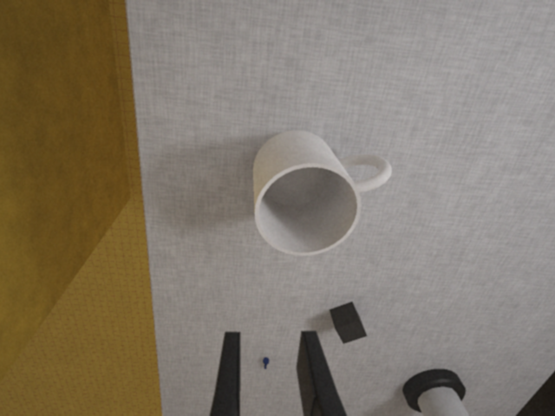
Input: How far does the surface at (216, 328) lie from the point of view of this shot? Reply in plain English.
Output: The depth is 43.4 centimeters.
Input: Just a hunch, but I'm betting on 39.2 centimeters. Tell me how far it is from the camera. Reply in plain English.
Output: The camera is 43.4 centimeters from the surface at (216, 328).
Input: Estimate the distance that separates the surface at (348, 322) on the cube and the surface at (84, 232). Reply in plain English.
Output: They're about 82 centimeters apart.
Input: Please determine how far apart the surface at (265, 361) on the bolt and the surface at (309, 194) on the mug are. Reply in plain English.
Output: ~27.4 centimeters
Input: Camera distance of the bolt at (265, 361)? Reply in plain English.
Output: Approximately 46.4 centimeters.
